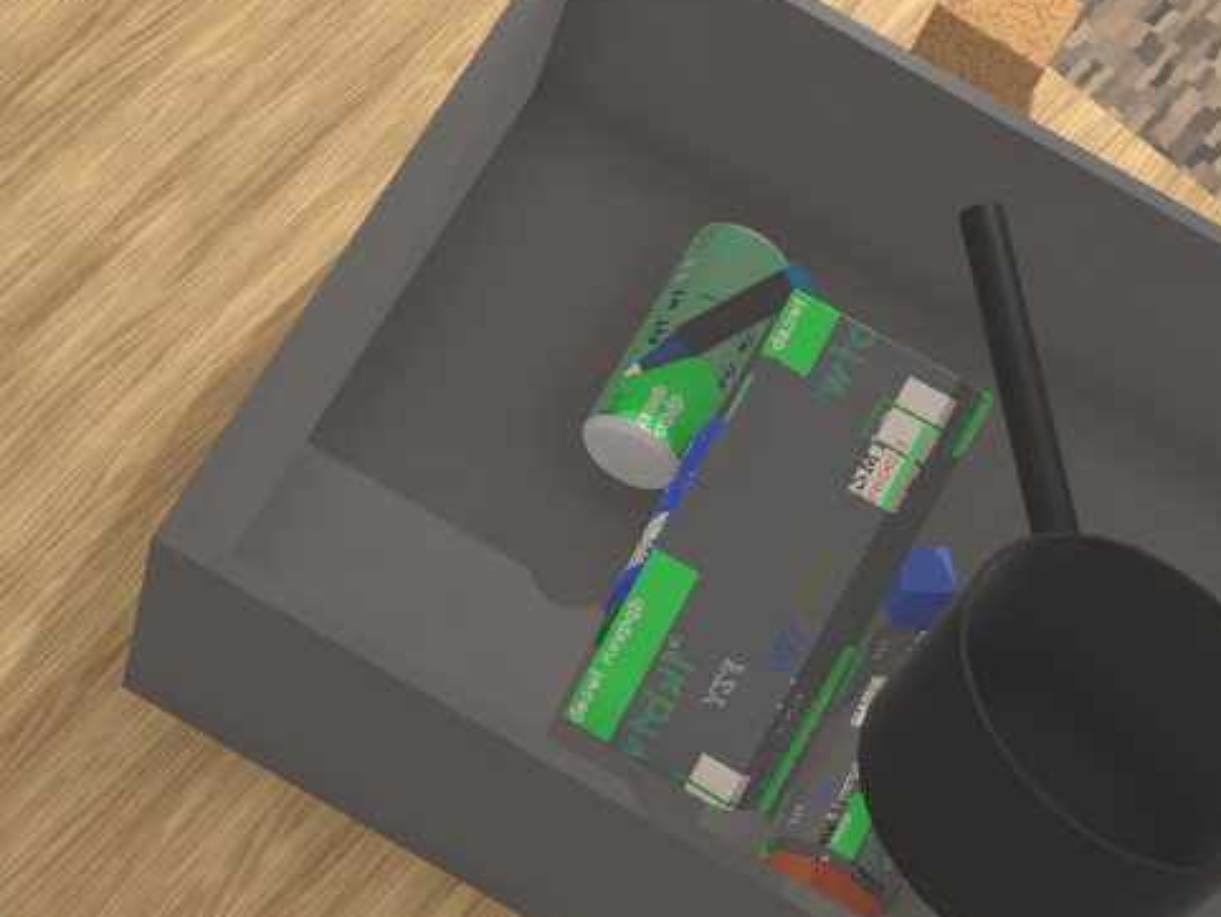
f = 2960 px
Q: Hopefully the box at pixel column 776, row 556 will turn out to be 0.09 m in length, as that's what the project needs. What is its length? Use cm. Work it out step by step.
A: Distance from the camera ≈ 120.6 cm
Opposite edges: (659, 774), (894, 343)
Span in the image = √((894 − 659)² + (774 − 343)²) = 491 px
True span = distance from the camera × span in the image / focal length = 120.6 × 491 / 2960 = 20.0 cm
